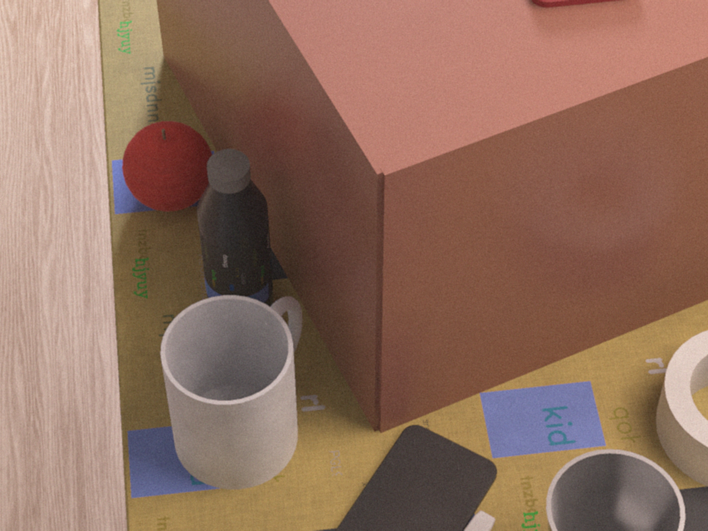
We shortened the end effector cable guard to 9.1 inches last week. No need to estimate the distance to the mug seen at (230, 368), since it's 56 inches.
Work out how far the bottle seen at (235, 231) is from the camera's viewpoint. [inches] 54.5 inches
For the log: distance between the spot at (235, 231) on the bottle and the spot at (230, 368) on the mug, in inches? 4.5 inches
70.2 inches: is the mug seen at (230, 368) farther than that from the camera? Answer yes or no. no
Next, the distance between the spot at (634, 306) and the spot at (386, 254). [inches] 11.7 inches
